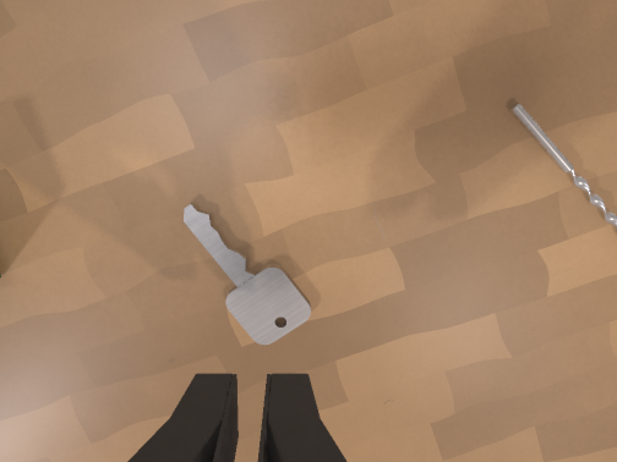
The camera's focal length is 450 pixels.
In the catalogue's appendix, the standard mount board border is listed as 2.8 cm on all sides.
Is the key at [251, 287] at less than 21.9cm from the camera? yes
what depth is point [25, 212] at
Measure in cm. 14.2cm
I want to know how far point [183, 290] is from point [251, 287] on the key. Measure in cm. 2.4cm
